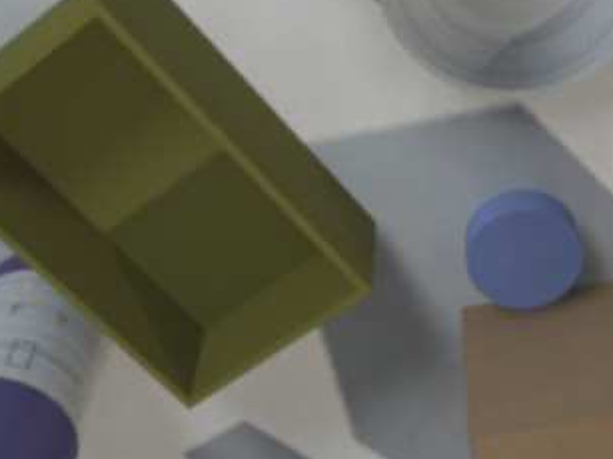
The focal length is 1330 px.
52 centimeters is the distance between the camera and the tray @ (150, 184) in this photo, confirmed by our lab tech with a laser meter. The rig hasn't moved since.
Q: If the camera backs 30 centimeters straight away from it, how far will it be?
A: 82 centimeters.
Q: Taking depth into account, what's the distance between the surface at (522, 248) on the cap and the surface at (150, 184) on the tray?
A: 14.5 centimeters.
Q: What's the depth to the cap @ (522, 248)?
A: 50.8 centimeters.
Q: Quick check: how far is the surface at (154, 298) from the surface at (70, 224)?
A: 4.5 centimeters.
